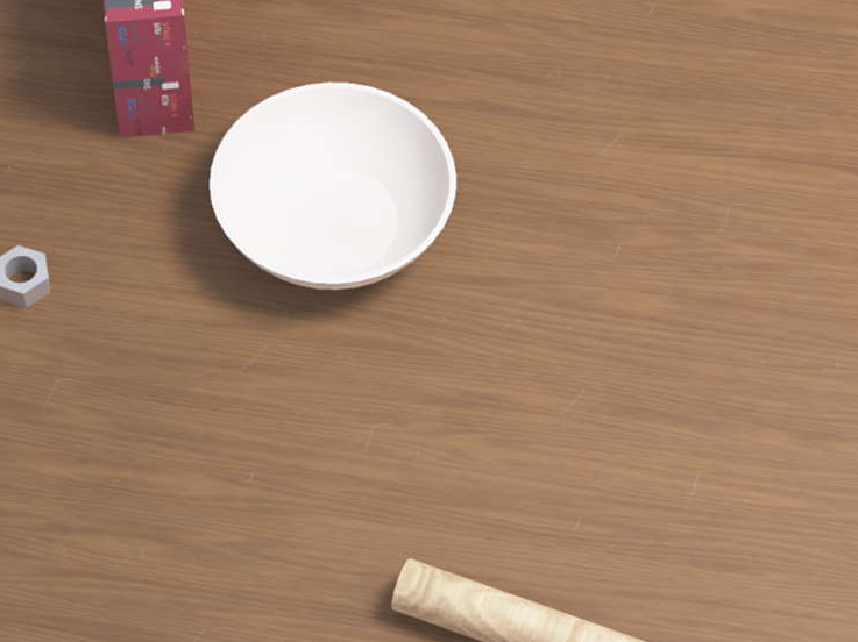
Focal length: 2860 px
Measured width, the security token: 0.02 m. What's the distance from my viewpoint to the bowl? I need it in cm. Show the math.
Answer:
Actual span: about 11.9 cm
Endpoints: (228, 132), (435, 236)
Span in pixels = sqrt((435 - 228)^2 + (236 - 132)^2) = 232 px
Distance from the camera = focal length * actual span / span in pixels = 2860 * 11.9 / 232 = 146.7 cm
